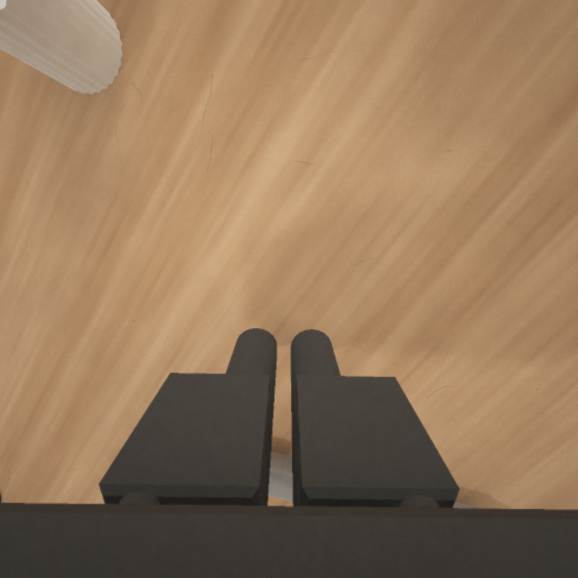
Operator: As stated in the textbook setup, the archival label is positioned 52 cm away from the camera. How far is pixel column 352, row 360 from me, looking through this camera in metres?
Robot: 0.101 m
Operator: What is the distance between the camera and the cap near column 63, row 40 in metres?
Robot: 0.071 m
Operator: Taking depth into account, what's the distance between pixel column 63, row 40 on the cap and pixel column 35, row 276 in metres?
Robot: 0.082 m
